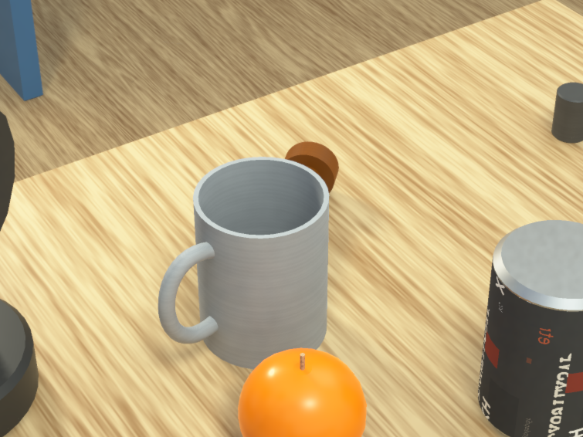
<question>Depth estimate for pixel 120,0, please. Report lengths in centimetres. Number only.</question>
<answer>269.8</answer>
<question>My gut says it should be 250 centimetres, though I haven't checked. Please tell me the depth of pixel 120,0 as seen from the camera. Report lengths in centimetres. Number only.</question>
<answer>269.8</answer>
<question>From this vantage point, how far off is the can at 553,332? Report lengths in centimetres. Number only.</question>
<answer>72.4</answer>
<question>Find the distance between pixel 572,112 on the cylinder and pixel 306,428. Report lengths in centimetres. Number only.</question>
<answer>38.4</answer>
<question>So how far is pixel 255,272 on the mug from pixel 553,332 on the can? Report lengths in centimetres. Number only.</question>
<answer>17</answer>
